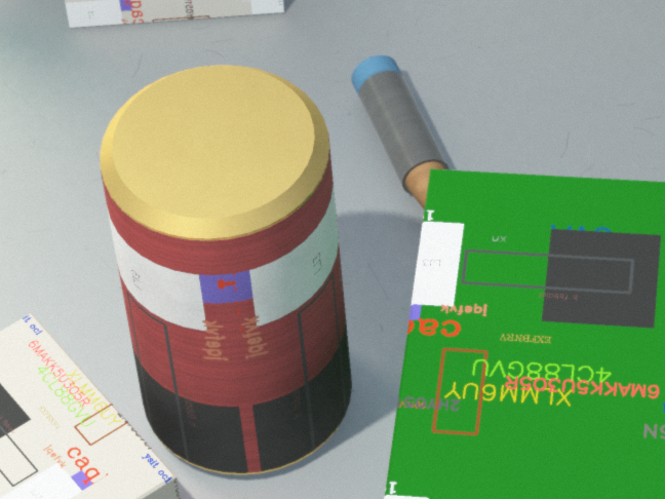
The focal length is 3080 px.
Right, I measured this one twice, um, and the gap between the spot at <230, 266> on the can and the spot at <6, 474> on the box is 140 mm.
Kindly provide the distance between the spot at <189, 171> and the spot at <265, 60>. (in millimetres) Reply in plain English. Straight line: 257 mm.
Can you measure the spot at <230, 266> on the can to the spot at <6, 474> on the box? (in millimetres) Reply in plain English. From what you told me, 140 mm.
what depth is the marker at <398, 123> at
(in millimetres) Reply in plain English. 1321 mm from the camera.
